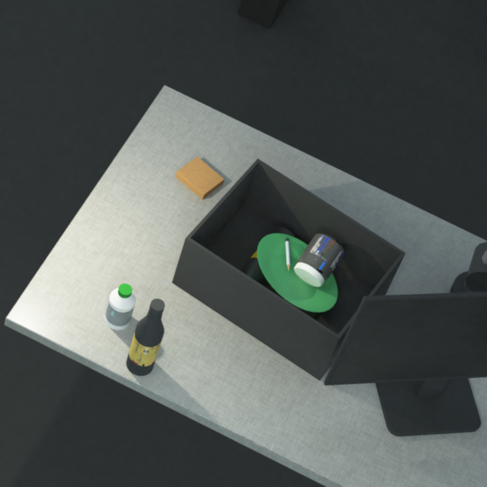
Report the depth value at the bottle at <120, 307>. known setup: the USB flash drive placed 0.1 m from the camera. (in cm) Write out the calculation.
Real span ≈ 5.4 cm
Edges: (108, 303), (133, 310)
Apparent span = sqrt((133 - 108)^2 + (310 - 303)^2) = 26 px
Focal length ≈ 1730 px
Depth = focal length * real span / apparent span = 1730 * 5.4 / 26 = 359.3 cm
